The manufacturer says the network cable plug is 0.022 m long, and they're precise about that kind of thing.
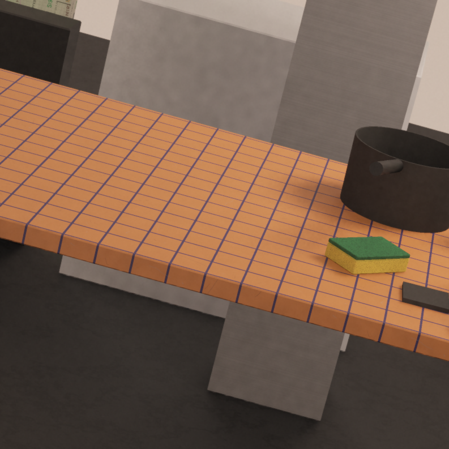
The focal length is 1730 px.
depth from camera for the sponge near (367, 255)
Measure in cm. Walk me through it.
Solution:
Real size ≈ 12.9 cm
Endpoints: (326, 256), (409, 254)
Size in the image = √((409 - 326)² + (256 - 254)²) = 83 px
Depth = focal length · real size / size in the image = 1730 · 12.9 / 83 = 268.9 cm
